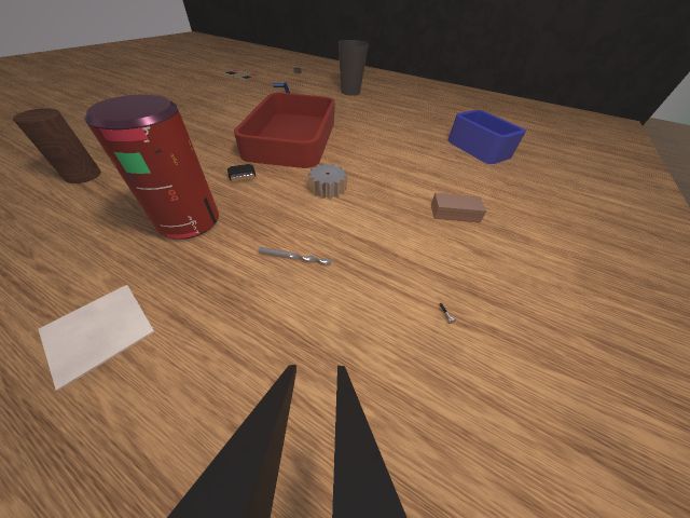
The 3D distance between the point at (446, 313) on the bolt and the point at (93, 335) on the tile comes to 11.6in.
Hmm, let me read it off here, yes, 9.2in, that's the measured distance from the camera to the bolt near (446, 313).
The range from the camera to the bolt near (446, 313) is 9.2in.
